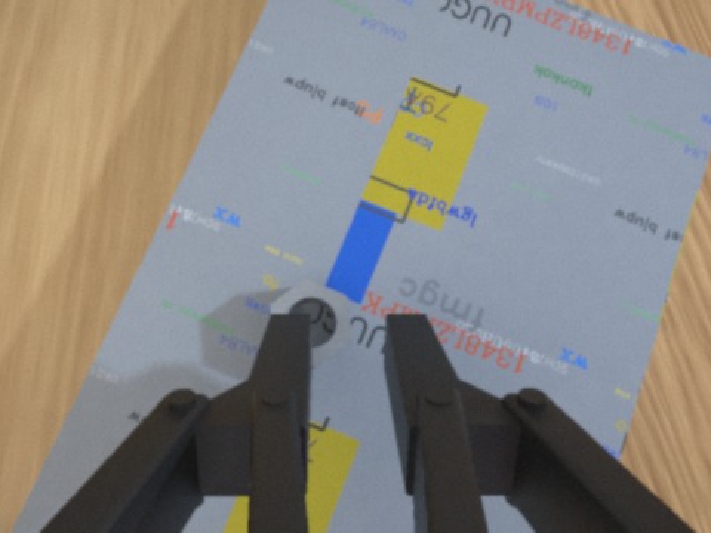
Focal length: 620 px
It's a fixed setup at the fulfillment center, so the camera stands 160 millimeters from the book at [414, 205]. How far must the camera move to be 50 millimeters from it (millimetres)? 110 millimeters
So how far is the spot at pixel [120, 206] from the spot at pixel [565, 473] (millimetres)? 134 millimeters
